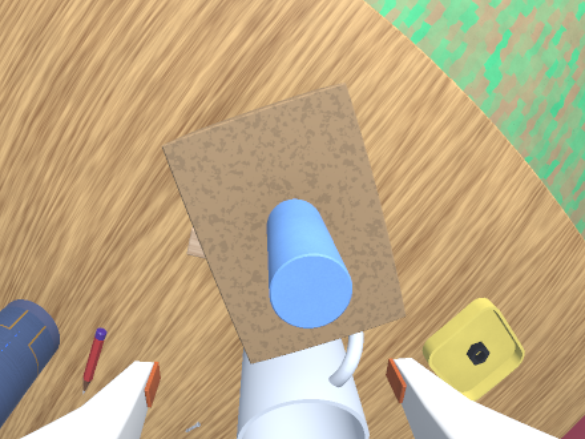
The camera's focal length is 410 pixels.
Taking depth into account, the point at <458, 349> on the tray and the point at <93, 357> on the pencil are 13.4 inches apart.
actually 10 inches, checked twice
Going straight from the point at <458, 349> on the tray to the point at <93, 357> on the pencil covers 10 inches.
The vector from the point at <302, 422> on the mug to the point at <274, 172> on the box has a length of 6.5 inches.
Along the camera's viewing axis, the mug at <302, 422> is 9.2 inches out.
